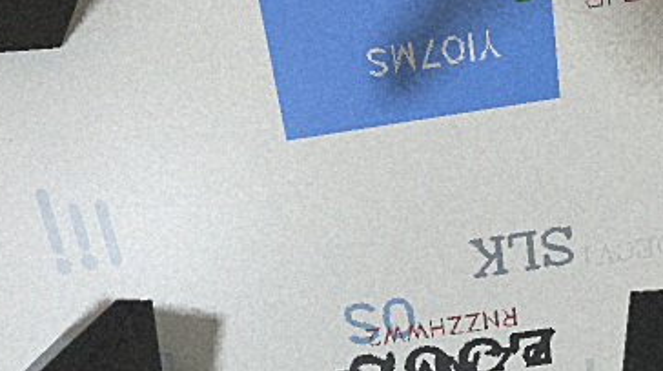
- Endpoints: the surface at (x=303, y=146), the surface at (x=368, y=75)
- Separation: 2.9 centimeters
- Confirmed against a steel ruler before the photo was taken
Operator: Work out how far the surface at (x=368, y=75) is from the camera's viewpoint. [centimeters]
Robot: 17.7 centimeters
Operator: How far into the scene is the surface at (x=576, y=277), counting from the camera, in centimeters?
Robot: 18.8 centimeters
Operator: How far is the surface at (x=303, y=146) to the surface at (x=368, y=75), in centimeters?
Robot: 2.9 centimeters
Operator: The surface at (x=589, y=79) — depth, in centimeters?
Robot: 17.2 centimeters
